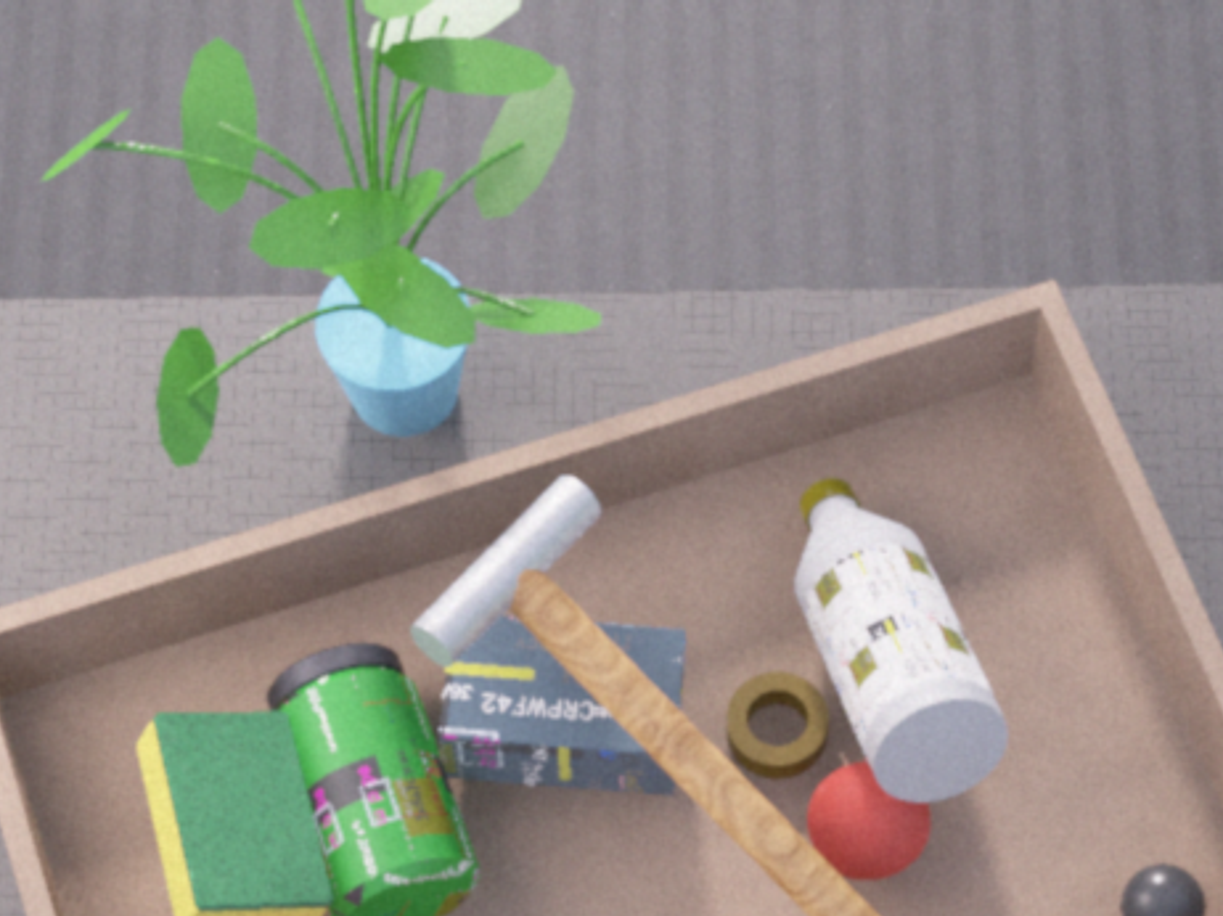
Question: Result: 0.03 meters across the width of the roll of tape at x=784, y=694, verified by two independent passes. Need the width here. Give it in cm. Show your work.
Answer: Actual size = 3.0 cm (your figure)
So the width is 3.0 cm.
